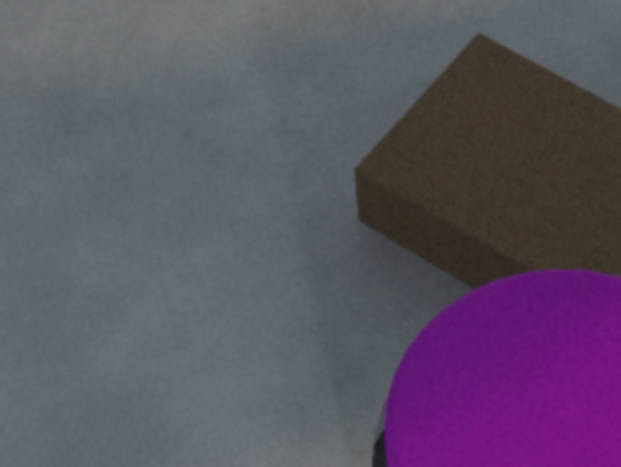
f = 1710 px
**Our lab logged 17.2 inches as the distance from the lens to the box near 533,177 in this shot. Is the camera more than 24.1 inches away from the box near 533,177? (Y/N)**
N.

